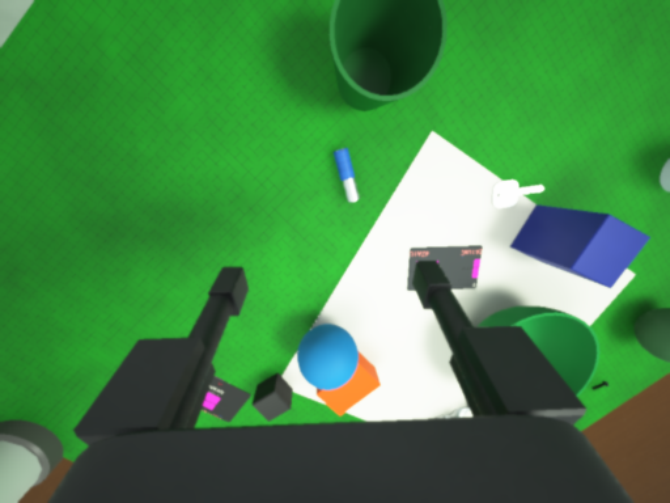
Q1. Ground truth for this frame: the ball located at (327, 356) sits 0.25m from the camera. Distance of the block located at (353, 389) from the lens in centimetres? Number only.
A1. 30.2

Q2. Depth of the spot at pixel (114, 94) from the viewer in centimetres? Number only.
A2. 22.9

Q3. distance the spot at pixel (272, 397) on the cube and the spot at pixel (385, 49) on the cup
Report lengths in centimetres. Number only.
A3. 36.8

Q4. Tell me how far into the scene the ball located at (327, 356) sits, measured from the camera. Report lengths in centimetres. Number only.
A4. 25

